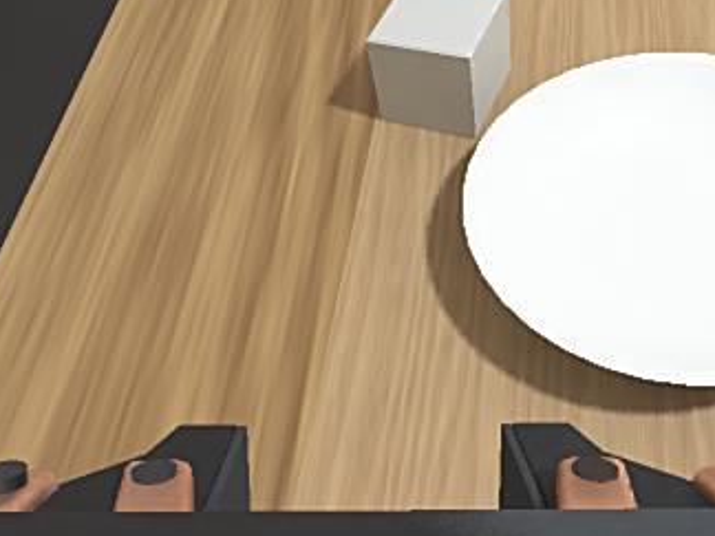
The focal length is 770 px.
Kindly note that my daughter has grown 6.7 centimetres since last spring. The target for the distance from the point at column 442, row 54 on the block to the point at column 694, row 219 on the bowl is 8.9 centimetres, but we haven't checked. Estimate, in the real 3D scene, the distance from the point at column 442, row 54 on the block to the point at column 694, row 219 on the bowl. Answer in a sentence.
Going straight from the point at column 442, row 54 on the block to the point at column 694, row 219 on the bowl covers 7.8 centimetres.

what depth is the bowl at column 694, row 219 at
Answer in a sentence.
The camera is separated from the bowl at column 694, row 219 by 19.2 centimetres.

